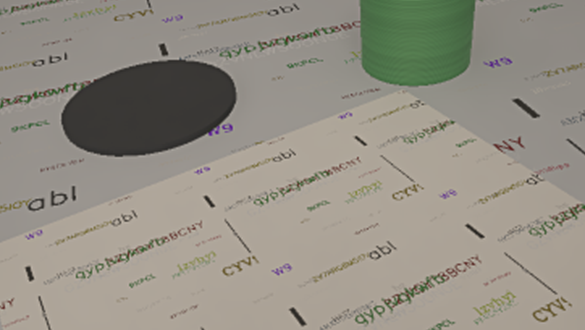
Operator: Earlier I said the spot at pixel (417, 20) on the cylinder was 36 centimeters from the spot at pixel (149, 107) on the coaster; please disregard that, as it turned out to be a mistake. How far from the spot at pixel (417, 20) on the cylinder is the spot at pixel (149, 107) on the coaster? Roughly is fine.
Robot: I get 14 centimeters.
